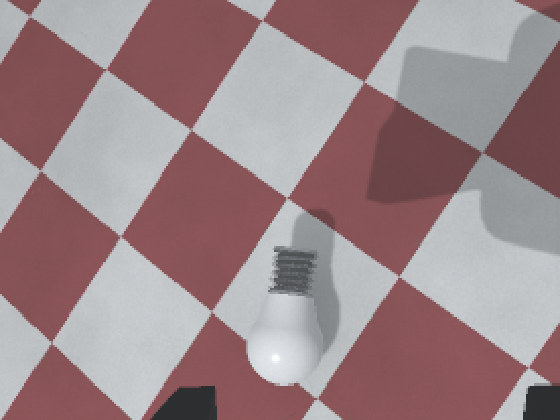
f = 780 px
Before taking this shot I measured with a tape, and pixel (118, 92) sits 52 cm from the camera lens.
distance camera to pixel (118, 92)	52 cm
